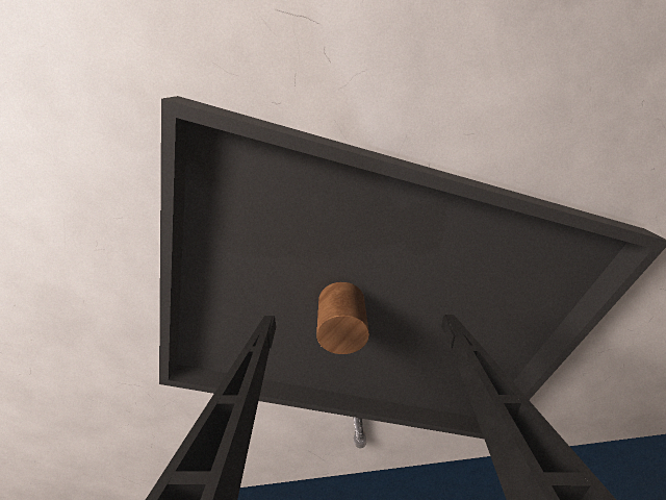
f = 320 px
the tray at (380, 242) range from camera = 0.208 m
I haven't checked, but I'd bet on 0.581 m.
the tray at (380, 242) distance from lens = 0.208 m
